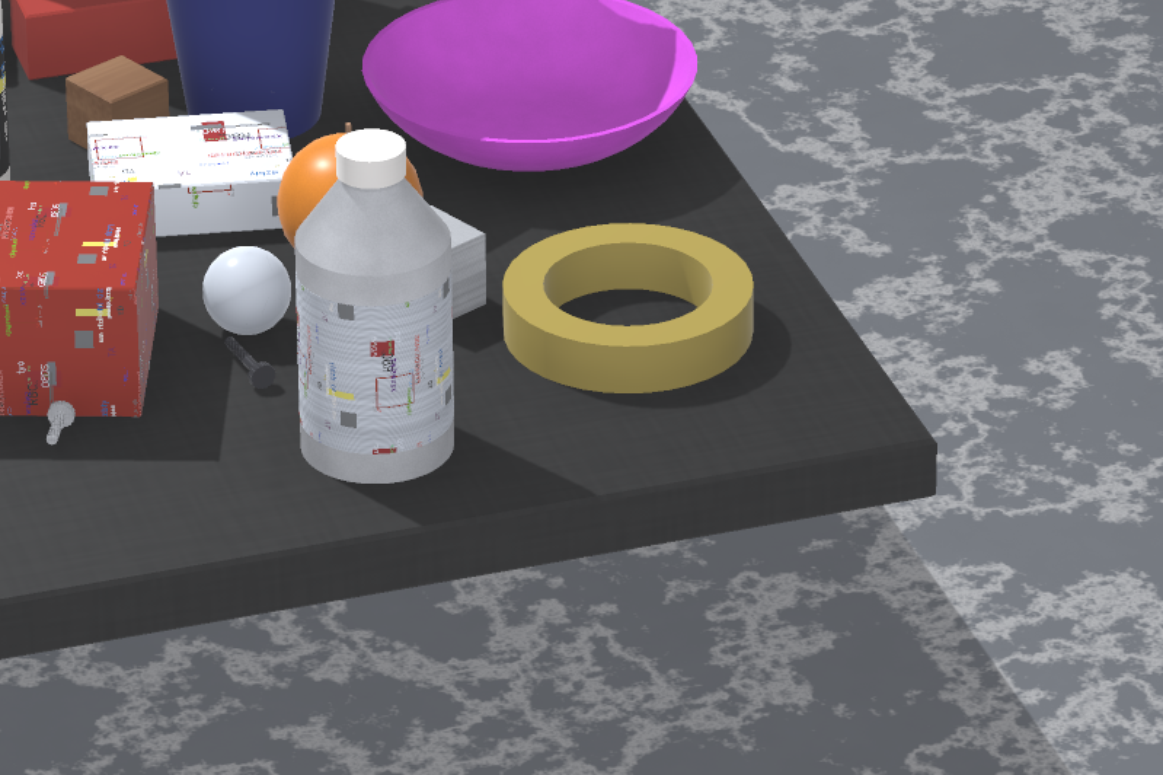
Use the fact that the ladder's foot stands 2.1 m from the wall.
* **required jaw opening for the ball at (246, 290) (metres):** 0.04
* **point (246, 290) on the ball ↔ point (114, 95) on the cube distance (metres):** 0.19
